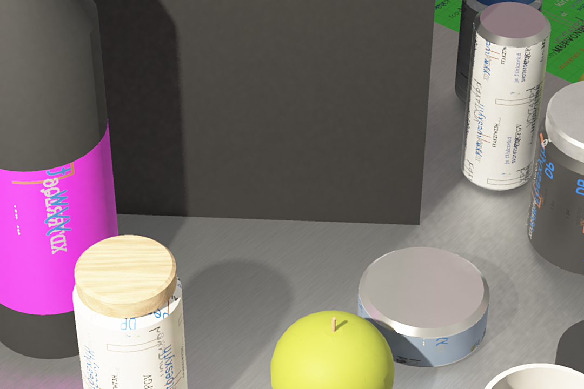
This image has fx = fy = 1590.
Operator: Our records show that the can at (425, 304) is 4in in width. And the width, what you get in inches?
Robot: 4in
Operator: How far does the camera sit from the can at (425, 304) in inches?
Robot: Approx. 49in
